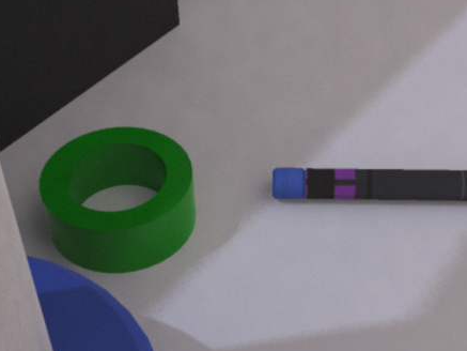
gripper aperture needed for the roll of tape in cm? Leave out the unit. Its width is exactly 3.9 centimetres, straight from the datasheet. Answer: 3.9
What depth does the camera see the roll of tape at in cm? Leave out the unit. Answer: 22.7
